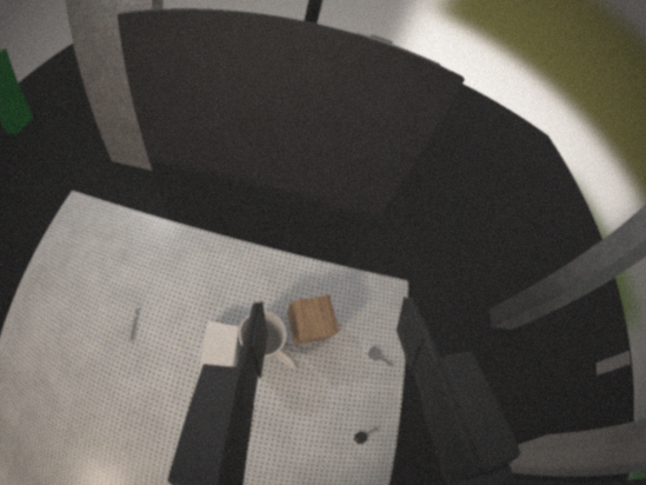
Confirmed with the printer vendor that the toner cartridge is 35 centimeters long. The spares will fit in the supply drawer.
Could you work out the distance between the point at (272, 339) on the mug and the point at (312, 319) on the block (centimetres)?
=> 8.5
